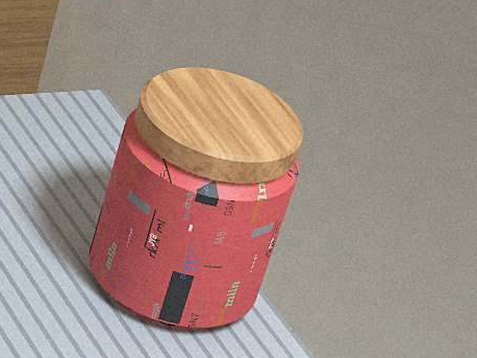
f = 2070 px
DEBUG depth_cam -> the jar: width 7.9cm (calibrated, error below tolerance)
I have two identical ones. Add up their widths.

It works out to 15.8cm.

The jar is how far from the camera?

That's 88.5cm.

